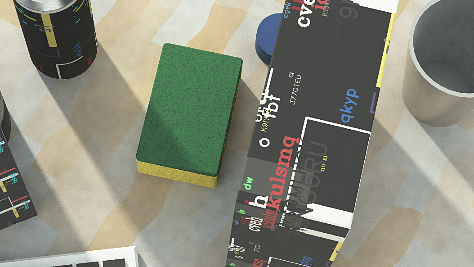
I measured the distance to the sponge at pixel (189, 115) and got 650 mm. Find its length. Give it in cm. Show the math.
Depth ≈ 65.0 cm (from the question)
Endpoints: (174, 179), (203, 50)
Apparent span = √((203 − 174)² + (179 − 50)²) = 132 px
Focal length ≈ 1200 px
Actual span = depth × apparent span / focal length = 65.0 × 132 / 1200 = 7.2 cm
